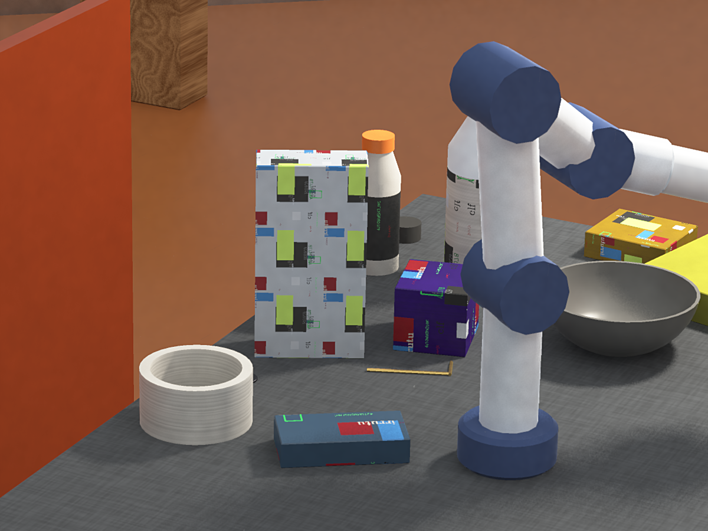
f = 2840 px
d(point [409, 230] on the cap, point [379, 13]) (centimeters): 287
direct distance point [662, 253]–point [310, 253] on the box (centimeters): 40
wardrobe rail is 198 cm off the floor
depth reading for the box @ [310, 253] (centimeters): 243
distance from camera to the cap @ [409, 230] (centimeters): 272
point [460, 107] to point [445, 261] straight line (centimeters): 46
